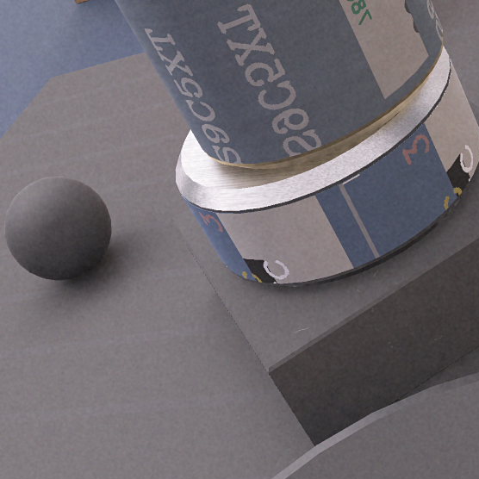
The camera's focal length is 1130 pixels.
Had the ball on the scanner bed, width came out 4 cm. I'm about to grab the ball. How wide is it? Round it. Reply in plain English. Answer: The width of the ball is 4 cm.
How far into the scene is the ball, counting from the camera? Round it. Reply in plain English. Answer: Measured from the camera, the ball is 42 cm away.
